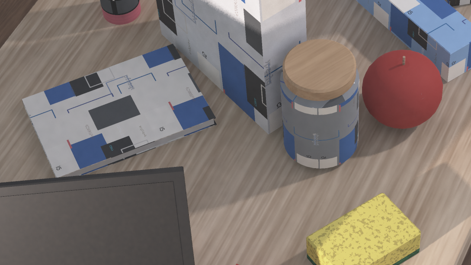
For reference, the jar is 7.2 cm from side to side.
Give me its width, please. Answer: 7.2 cm
